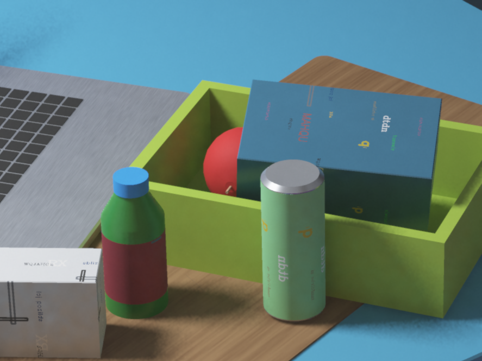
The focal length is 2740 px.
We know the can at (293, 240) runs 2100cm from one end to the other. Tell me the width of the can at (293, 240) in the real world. Roughly 5cm.
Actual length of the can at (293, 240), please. It looks closer to 14cm, so I'd double-check that 2100cm.
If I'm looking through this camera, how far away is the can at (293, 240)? Roughly 228cm.
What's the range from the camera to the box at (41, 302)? Roughly 227cm.
